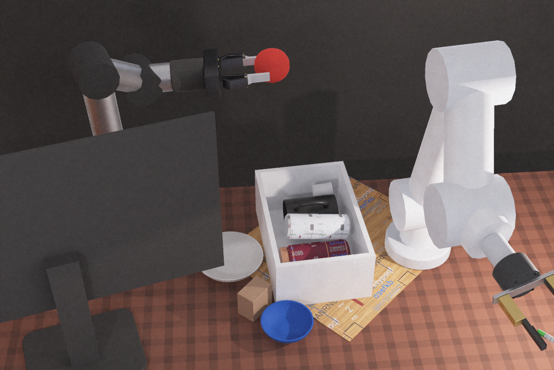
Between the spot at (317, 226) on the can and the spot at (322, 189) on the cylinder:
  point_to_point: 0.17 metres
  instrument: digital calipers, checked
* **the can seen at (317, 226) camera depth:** 2.24 metres
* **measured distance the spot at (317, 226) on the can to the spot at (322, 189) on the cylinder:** 0.17 metres
